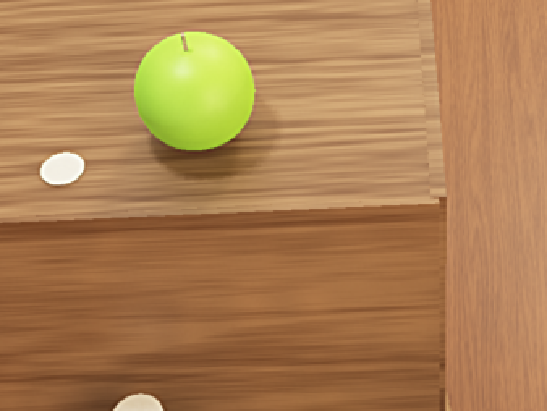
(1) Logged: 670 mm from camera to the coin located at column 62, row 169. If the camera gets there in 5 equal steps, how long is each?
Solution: 134 mm
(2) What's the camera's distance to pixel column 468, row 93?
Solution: 1129 mm
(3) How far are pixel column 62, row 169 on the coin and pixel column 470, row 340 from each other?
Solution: 401 mm
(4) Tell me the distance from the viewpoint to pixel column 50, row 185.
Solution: 665 mm
